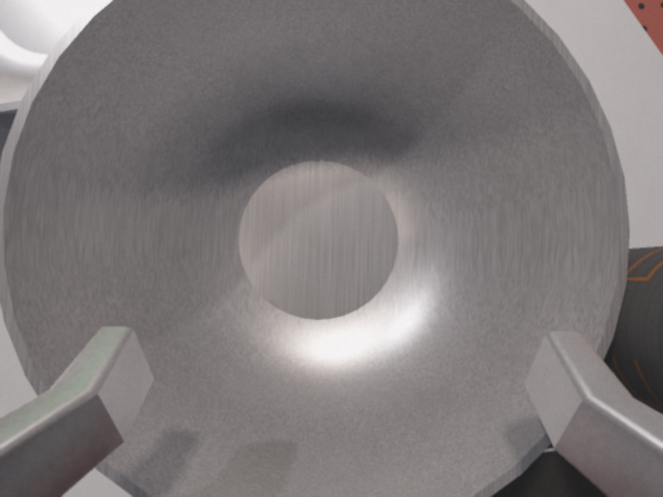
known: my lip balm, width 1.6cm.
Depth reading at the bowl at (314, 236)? Depth: 18.3cm.
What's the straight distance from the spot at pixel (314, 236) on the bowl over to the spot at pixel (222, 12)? Estimated: 9.5cm.
